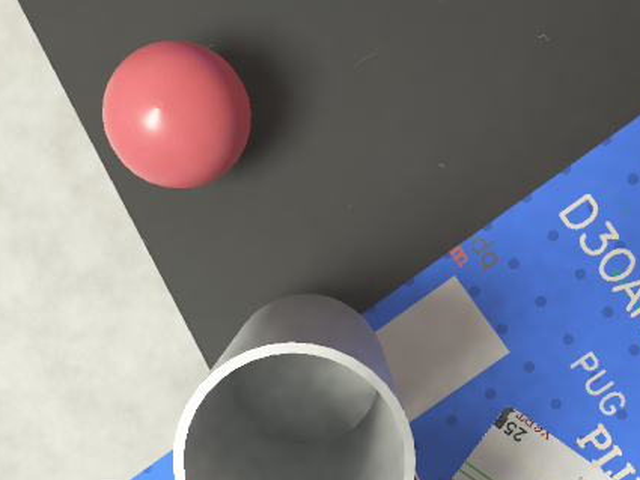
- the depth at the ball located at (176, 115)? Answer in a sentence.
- Seen from the camera, the ball located at (176, 115) lies at a depth of 9 inches.
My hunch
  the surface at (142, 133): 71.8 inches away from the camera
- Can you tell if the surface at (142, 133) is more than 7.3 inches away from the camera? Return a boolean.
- True
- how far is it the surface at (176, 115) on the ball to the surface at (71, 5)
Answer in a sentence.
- From the surface at (176, 115) on the ball to the surface at (71, 5) it is 3.8 inches.
